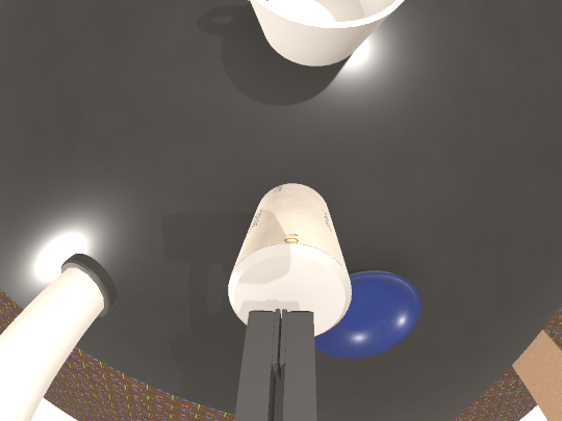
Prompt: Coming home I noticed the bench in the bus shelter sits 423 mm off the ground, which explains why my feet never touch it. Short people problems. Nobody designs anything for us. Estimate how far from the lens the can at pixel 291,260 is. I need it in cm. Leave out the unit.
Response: 12.6

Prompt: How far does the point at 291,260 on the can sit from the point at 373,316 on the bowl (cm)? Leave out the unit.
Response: 21

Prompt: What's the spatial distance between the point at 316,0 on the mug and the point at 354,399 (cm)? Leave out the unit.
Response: 52.1

